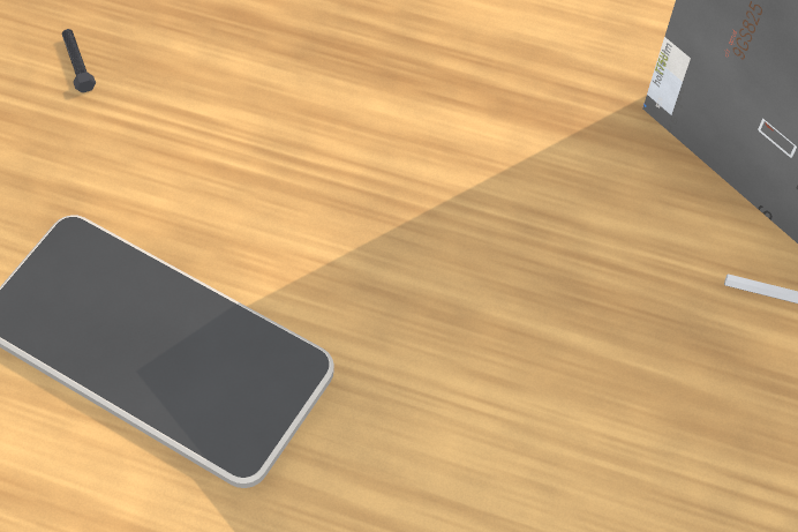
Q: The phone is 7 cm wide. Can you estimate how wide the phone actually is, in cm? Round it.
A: 7
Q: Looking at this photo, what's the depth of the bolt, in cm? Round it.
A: 67
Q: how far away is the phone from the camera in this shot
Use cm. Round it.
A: 59
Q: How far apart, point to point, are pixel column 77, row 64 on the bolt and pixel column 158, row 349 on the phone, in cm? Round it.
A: 16
